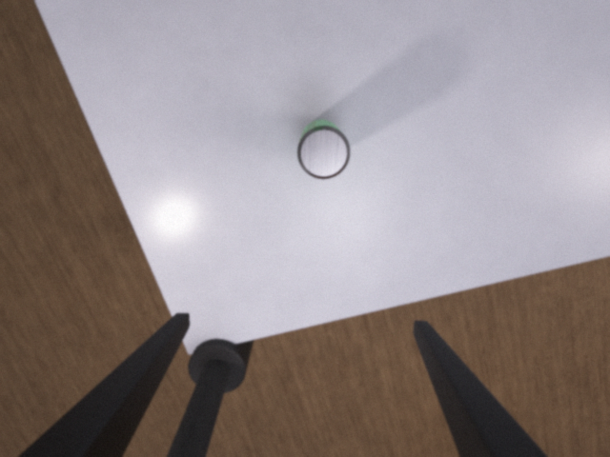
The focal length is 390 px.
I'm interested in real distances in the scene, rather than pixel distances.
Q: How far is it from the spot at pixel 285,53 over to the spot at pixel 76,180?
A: Going straight from the spot at pixel 285,53 to the spot at pixel 76,180 covers 108.9 centimetres.
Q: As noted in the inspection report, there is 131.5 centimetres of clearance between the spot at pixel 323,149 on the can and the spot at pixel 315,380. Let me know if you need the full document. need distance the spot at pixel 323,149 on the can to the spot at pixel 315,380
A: A string stretched from the spot at pixel 323,149 on the can to the spot at pixel 315,380 would measure 131.5 centimetres.
